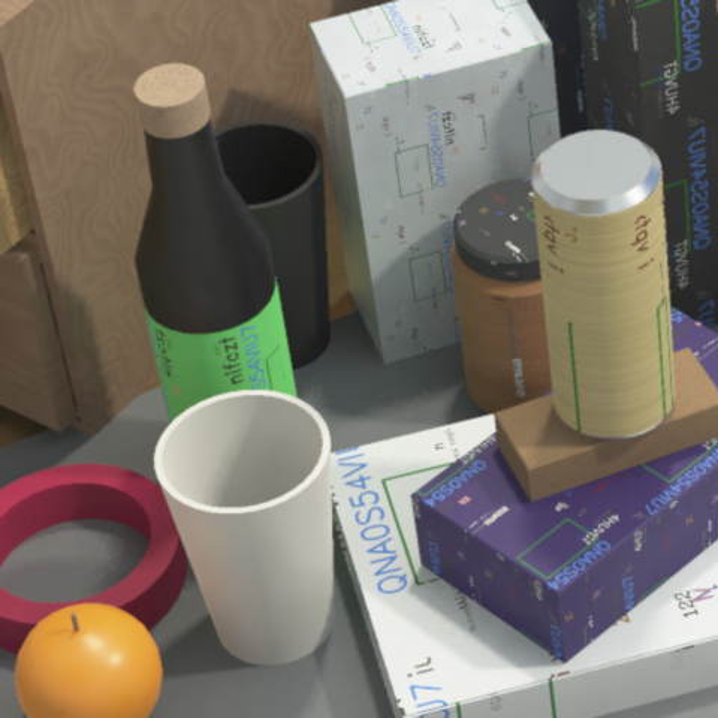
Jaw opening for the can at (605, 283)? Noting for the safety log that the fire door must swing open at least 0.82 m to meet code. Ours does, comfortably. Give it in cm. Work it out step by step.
Distance ~ 128.1 cm
Endpoints: (544, 290), (667, 278)
Size in pixels = sqrt((667 - 544)**2 + (290 - 278)**2) = 124 px
Focal length ~ 3090 px
Actual size = distance * size in pixels / focal length = 128.1 * 124 / 3090 = 5.1 cm
